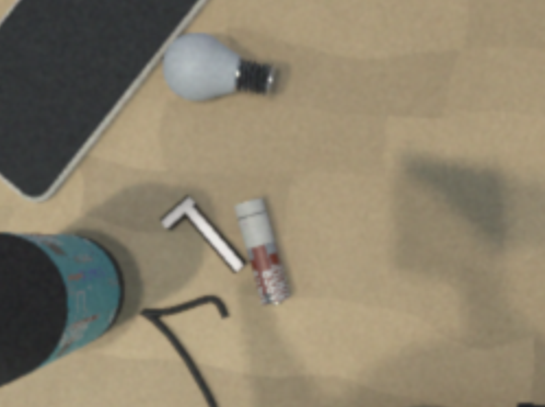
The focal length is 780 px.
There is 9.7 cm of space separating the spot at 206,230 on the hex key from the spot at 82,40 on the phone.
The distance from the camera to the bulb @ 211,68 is 30.5 cm.
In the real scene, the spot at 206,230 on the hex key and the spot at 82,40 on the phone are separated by 9.7 cm, point to point.
